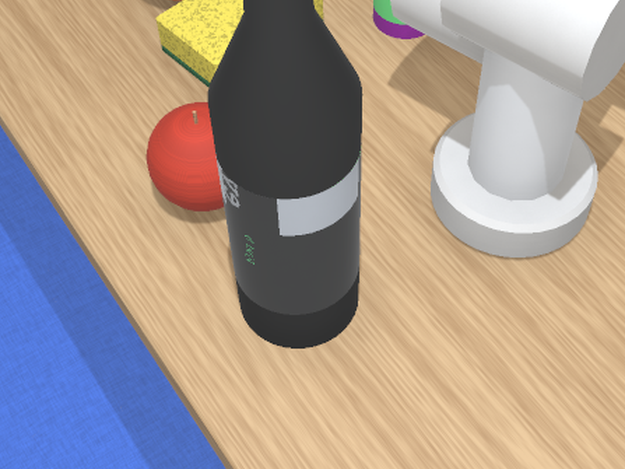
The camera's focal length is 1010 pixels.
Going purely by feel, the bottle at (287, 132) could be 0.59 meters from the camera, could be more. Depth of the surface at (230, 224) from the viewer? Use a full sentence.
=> The distance between the lens and the surface at (230, 224) is 0.55 meters.
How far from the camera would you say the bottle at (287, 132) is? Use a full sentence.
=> The z-distance from the camera to the bottle at (287, 132) is 0.463 meters.
